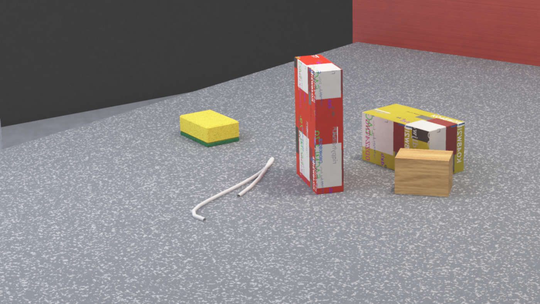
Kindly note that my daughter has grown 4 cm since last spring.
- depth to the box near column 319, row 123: 152 cm
